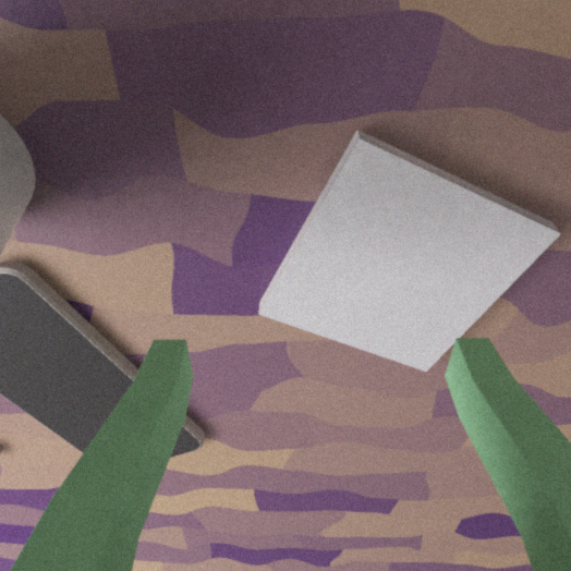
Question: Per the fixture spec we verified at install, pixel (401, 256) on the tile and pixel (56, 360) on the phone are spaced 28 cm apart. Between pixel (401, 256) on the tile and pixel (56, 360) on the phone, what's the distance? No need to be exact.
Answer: 28 cm

